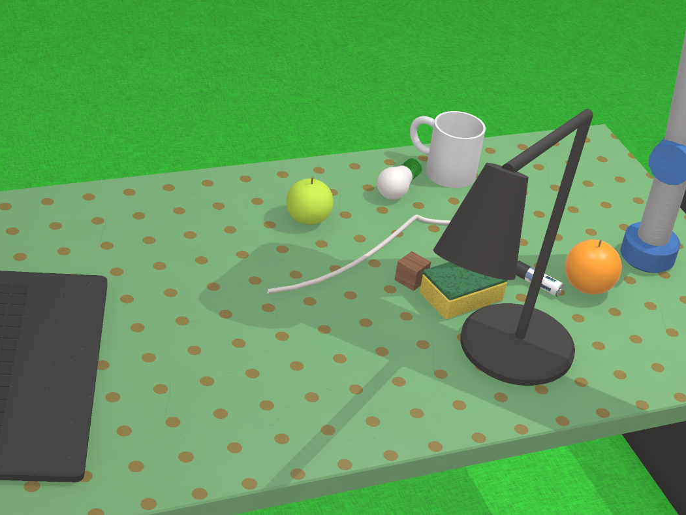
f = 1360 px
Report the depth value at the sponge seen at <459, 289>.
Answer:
5.3 feet
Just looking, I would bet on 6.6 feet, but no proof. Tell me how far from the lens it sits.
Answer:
5.3 feet
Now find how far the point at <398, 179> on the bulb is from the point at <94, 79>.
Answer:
5.1 feet
